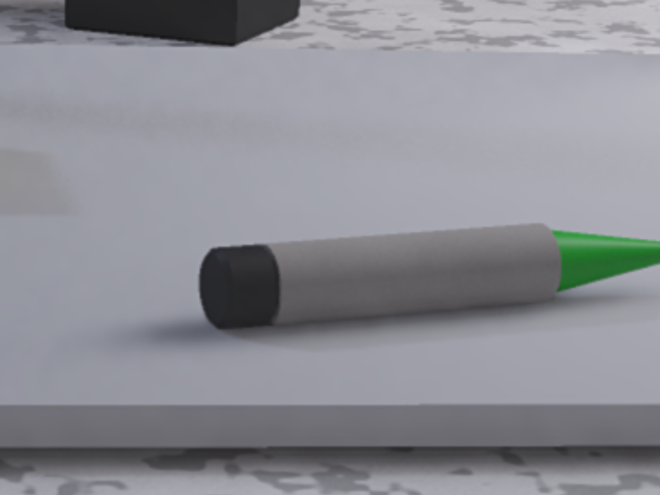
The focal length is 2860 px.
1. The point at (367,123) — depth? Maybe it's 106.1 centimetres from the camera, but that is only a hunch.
67.3 centimetres
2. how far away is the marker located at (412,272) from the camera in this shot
50.5 centimetres
